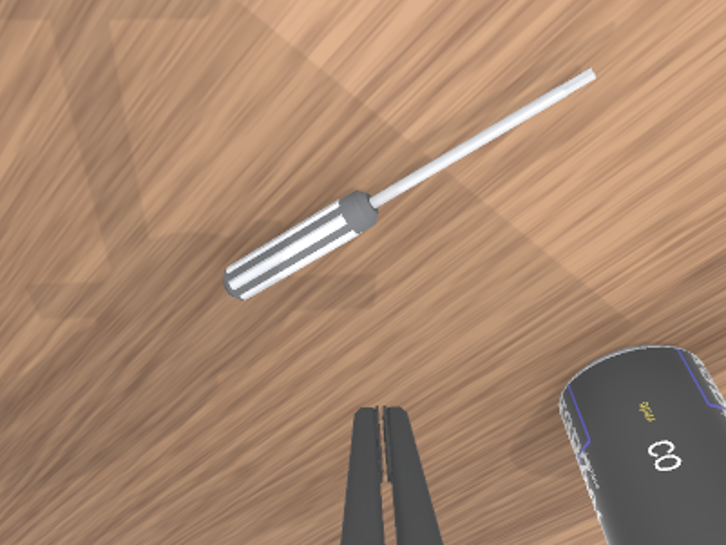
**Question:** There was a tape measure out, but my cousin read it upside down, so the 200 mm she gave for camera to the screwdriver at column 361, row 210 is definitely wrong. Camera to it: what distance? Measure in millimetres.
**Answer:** 235 mm.

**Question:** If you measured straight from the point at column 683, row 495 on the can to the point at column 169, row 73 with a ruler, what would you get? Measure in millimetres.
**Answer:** 253 mm.

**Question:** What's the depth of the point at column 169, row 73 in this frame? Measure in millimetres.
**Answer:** 208 mm.

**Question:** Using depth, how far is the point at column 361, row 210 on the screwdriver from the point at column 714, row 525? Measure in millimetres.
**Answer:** 183 mm.

